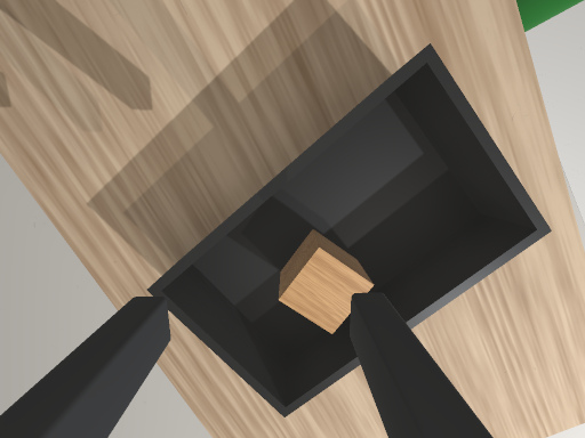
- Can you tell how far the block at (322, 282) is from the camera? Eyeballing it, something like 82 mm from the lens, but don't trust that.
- about 167 mm
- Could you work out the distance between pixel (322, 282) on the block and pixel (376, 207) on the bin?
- about 76 mm
